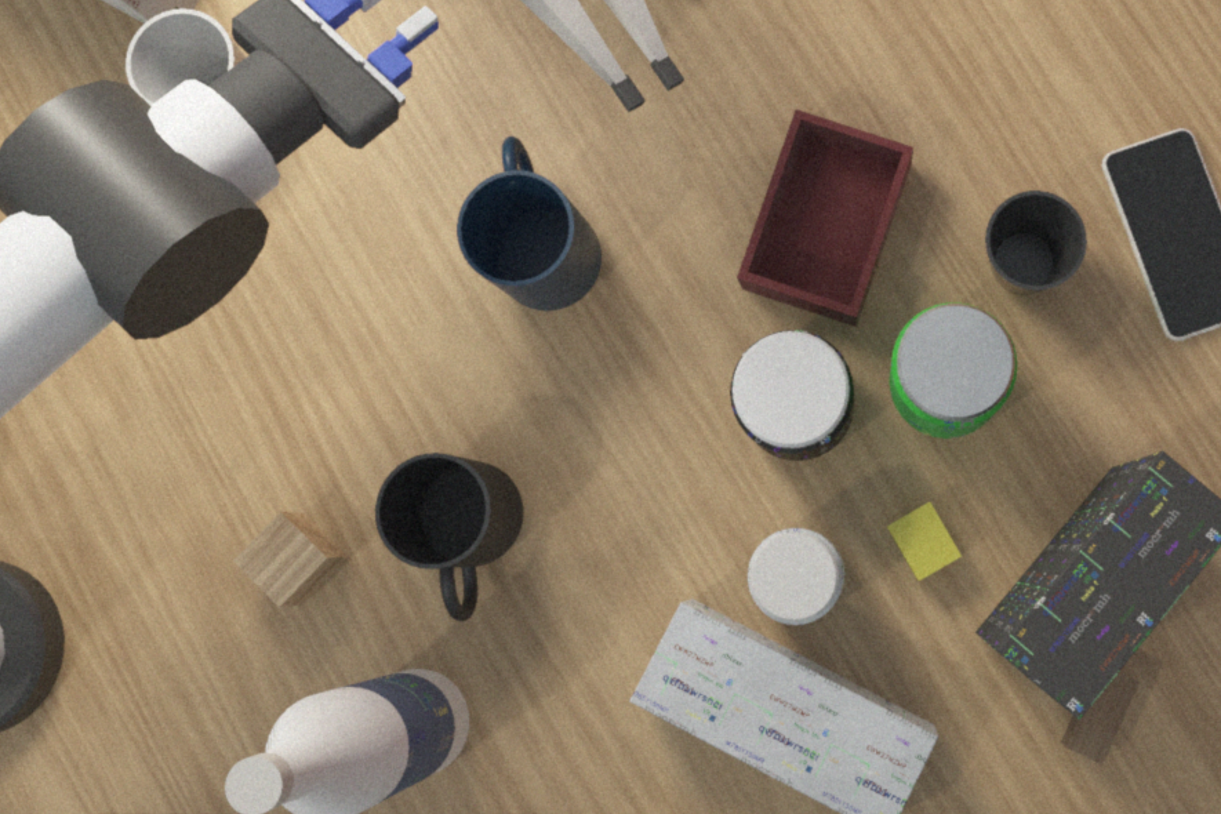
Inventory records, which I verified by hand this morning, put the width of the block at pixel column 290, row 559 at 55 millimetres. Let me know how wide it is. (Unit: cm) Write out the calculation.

Physical span = 5.5 cm (from the question)
There's nothing to calculate: the width is 5.5 cm.
